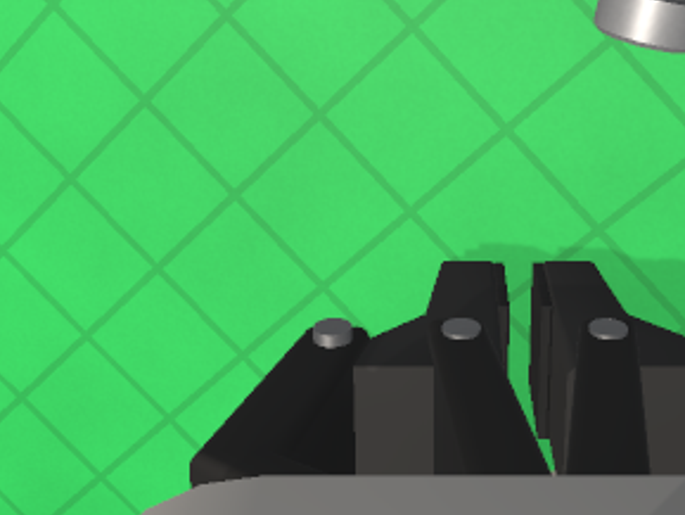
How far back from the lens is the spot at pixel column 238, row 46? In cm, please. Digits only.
14.9

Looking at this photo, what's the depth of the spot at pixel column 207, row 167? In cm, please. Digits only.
16

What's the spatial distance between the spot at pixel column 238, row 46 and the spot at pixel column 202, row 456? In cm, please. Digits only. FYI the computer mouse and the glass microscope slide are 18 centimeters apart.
7.7

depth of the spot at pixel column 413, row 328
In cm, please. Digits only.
11.8

